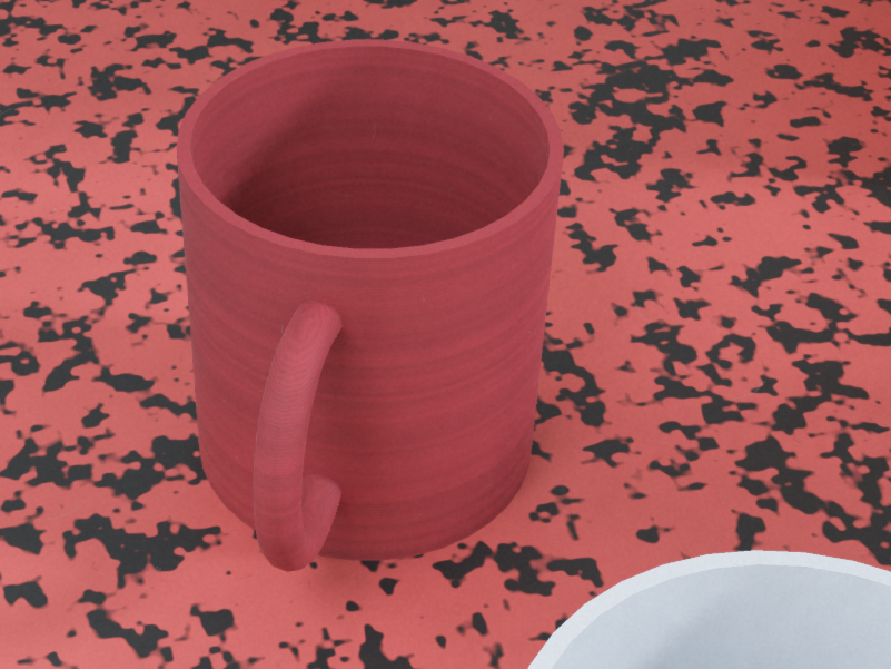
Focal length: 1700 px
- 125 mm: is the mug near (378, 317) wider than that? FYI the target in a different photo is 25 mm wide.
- no
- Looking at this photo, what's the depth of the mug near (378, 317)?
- 348 mm
